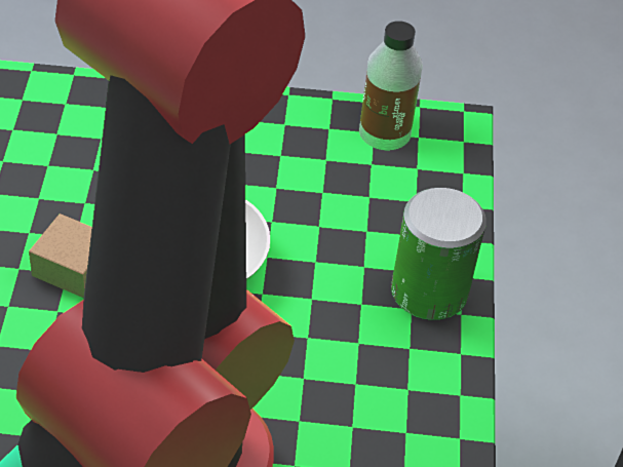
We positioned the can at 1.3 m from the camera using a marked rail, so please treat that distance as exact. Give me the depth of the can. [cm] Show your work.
Distance = 130.0 cm (given)
No estimate is needed, so the answer is 130.0 cm.
